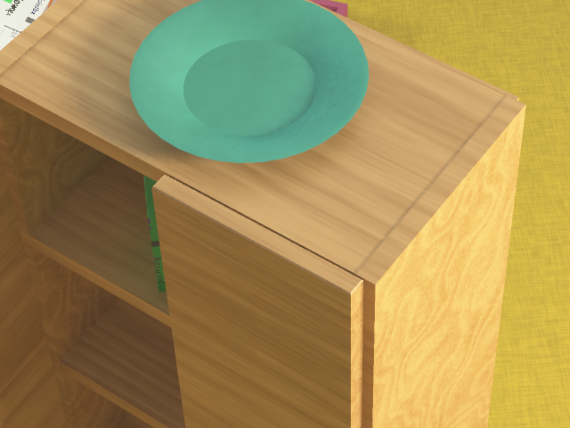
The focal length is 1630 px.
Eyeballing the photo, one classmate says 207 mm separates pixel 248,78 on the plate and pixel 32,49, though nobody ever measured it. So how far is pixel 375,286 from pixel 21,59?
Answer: About 316 mm.
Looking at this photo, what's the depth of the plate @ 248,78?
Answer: About 1121 mm.
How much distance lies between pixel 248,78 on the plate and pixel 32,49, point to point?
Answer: About 158 mm.
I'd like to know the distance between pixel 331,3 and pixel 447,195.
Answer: About 993 mm.
